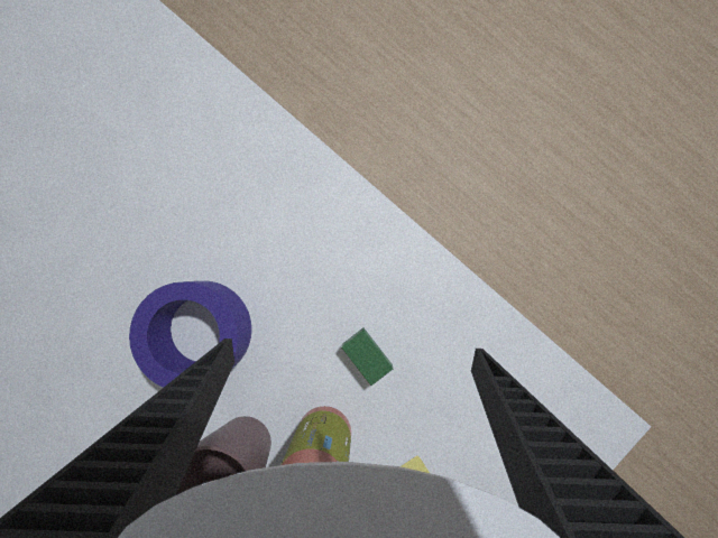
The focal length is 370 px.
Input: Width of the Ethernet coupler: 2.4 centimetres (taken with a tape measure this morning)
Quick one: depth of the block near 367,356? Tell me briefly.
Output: Maybe 40.5 centimetres.
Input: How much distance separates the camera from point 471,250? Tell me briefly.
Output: About 135.8 centimetres from the camera.
